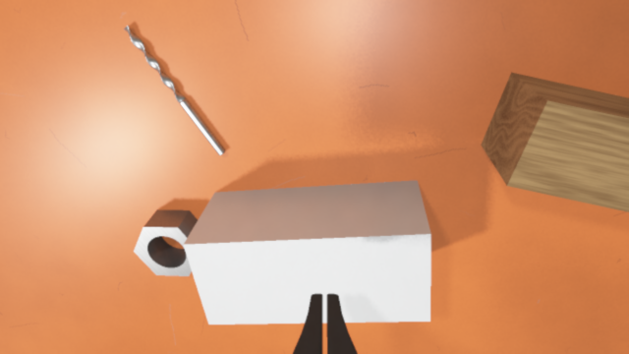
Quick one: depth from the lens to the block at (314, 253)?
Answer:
14.3 cm
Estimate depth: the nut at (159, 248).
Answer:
18.9 cm
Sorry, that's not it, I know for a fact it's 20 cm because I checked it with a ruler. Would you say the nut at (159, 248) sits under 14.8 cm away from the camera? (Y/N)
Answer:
N
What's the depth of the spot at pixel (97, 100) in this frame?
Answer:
17.4 cm
